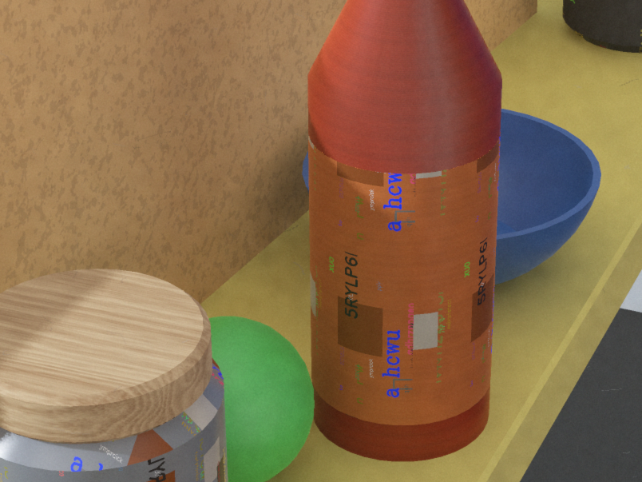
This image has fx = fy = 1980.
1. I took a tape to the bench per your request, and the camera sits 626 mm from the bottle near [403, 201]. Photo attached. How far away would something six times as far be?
3756 mm
